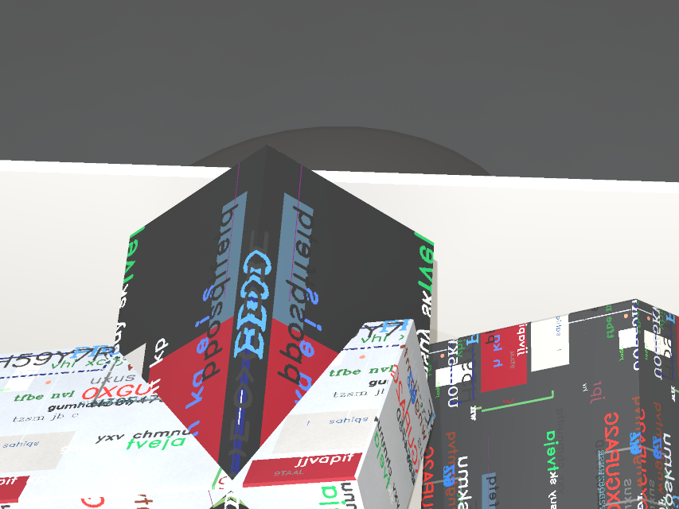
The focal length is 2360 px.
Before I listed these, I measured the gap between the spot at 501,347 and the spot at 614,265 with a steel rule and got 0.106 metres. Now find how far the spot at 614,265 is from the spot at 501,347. 0.106 metres
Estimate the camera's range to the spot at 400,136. 1.212 metres
